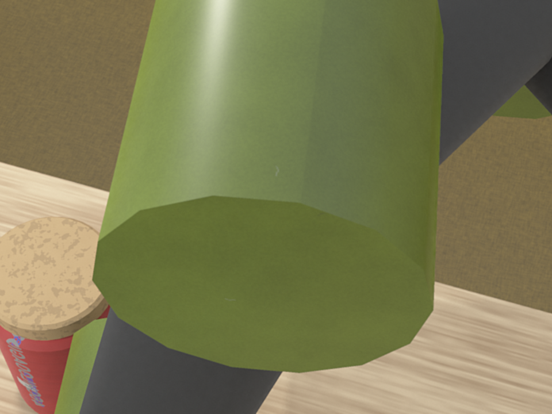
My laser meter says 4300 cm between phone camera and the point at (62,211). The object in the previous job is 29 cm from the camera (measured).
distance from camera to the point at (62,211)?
It looks closer to 76.5 cm, so I'd double-check that 4300 cm.
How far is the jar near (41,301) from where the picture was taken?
about 59 cm
